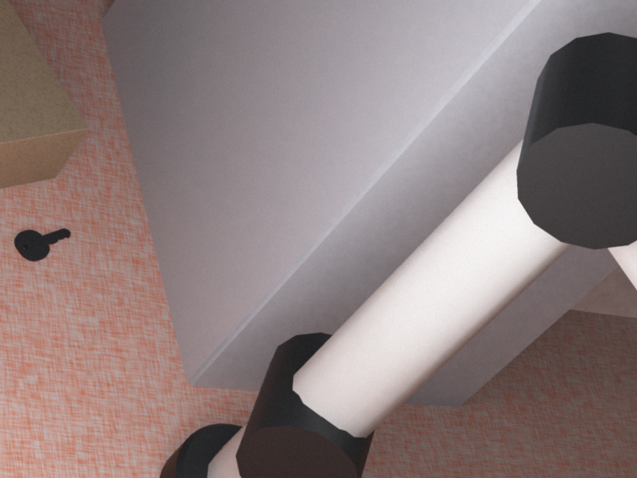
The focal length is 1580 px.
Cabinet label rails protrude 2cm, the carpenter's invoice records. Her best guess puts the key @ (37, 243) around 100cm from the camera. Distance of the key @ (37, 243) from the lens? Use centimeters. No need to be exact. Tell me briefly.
120cm from the camera.

